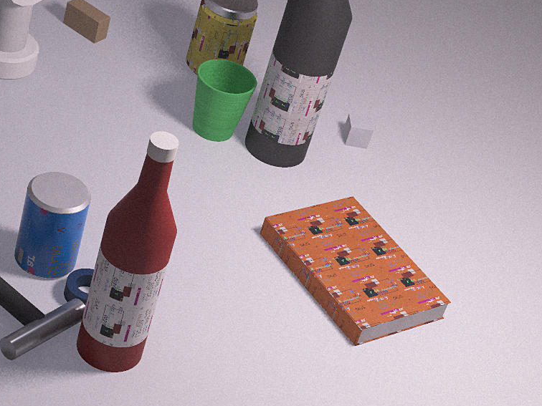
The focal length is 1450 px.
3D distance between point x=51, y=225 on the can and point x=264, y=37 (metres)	0.71
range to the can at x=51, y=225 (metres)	1.65
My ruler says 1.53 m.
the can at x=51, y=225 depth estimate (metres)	1.53
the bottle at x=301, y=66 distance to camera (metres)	1.76
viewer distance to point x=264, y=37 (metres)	2.09
